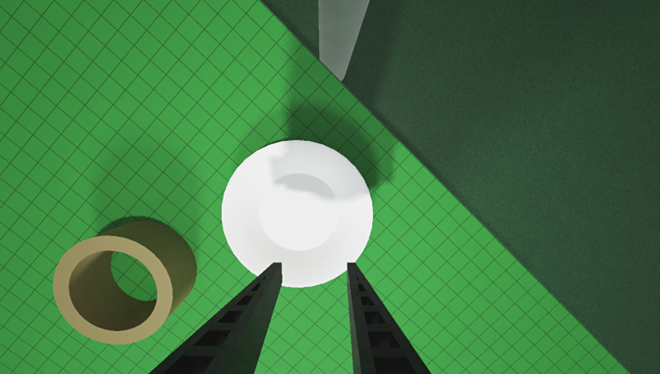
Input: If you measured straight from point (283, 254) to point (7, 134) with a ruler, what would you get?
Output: About 29.2 centimeters.
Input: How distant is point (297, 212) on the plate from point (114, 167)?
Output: About 18.9 centimeters.
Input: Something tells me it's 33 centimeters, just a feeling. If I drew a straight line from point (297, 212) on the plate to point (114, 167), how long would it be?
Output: About 18.9 centimeters.
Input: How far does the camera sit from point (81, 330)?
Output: About 24.3 centimeters.
